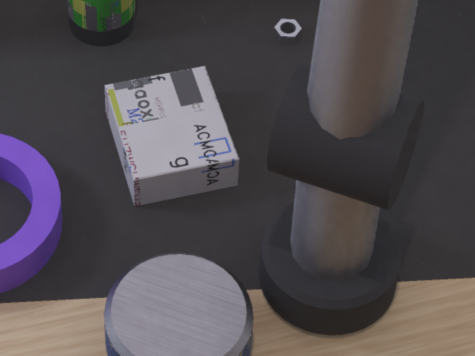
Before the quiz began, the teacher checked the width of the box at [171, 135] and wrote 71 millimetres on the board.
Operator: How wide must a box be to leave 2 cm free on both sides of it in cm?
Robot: 11.1 cm
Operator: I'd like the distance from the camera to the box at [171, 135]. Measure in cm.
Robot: 102.1 cm
